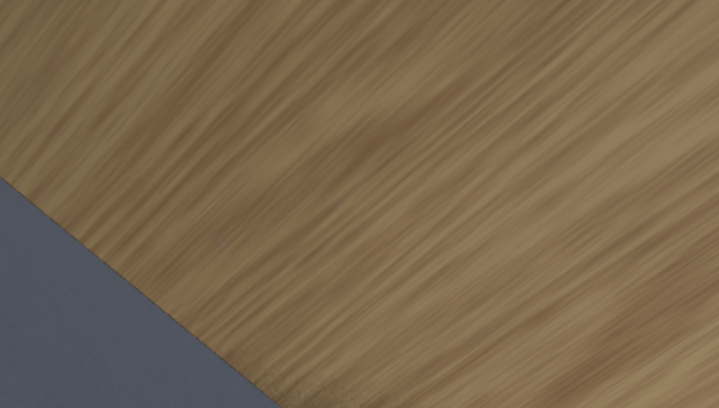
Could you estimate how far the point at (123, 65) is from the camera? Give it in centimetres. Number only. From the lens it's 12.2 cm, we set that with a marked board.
12.2
